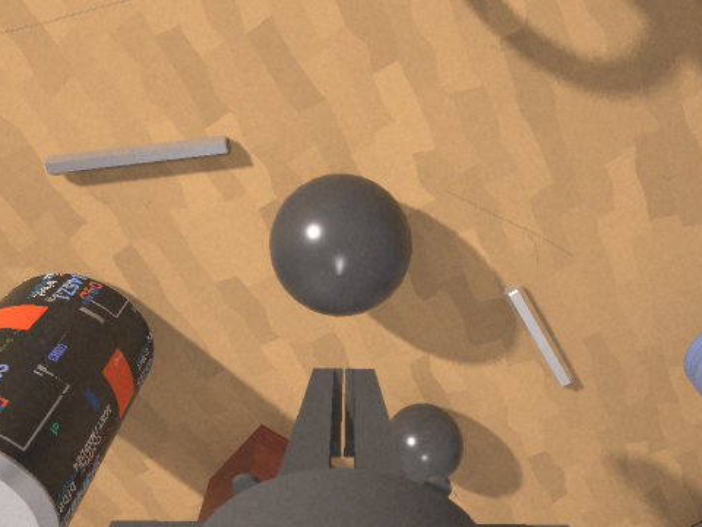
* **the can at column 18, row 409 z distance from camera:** 7.7 in.
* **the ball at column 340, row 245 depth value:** 8.1 in.
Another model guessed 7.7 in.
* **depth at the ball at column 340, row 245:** 8.1 in.
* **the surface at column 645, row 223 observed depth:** 10.2 in.
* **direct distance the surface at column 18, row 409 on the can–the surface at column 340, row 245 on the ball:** 4.8 in.
